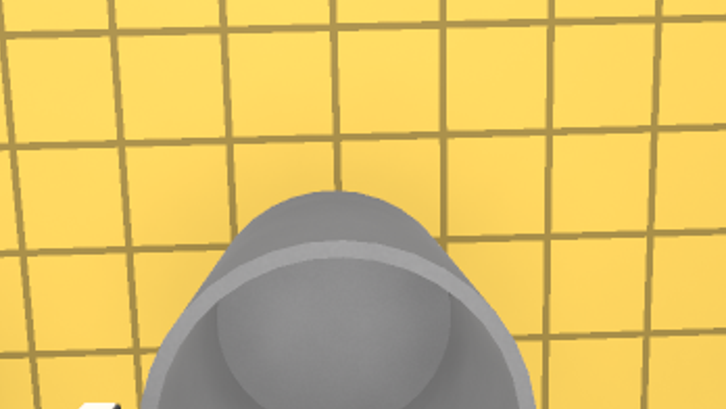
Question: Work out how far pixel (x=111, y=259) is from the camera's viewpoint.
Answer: 220 mm

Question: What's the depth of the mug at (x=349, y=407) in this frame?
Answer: 224 mm

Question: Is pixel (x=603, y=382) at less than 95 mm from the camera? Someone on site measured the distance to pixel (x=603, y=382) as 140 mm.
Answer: Nope

